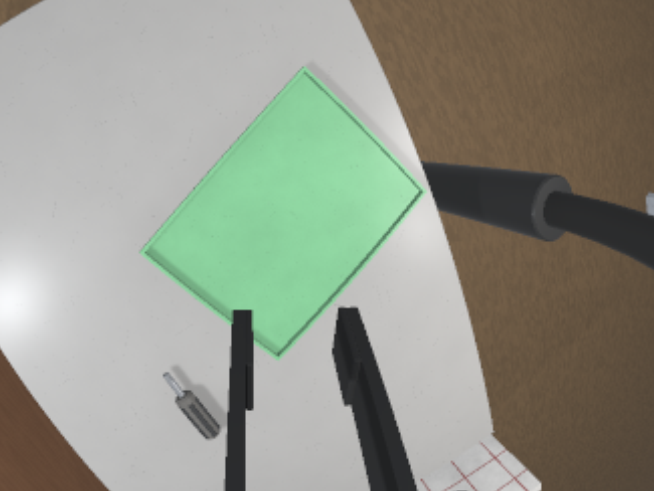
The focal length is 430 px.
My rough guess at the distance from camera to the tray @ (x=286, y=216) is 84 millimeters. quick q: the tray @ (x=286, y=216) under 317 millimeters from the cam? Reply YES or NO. NO.
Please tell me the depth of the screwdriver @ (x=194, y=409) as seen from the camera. About 430 millimeters.
